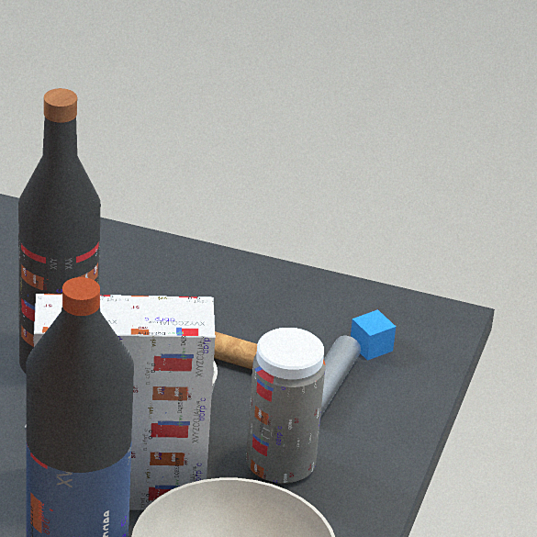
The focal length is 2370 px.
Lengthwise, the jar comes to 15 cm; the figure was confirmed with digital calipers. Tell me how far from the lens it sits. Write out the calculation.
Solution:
Actual size ≈ 15.0 cm (your figure)
Opposite edges: (277, 482), (293, 327)
Size in pixels = √((293 − 277)² + (482 − 327)²) = 156 px
Depth = focal length × actual size / size in pixels = 2370 × 15.0 / 156 = 227.9 cm
